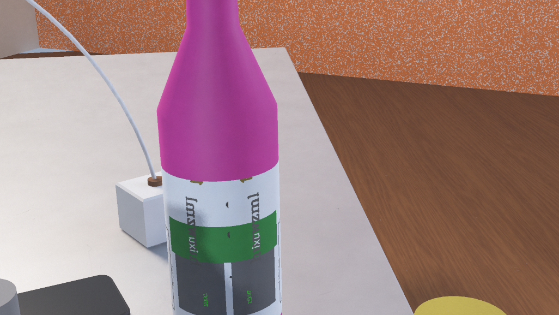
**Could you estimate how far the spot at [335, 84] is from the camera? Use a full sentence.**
The spot at [335, 84] has a depth from the camera of 366 cm.

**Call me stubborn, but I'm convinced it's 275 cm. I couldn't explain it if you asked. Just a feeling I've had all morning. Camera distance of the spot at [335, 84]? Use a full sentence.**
The spot at [335, 84] sits 366 cm from the camera.

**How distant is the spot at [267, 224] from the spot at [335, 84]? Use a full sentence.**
Going straight from the spot at [335, 84] to the spot at [267, 224] covers 321 cm.

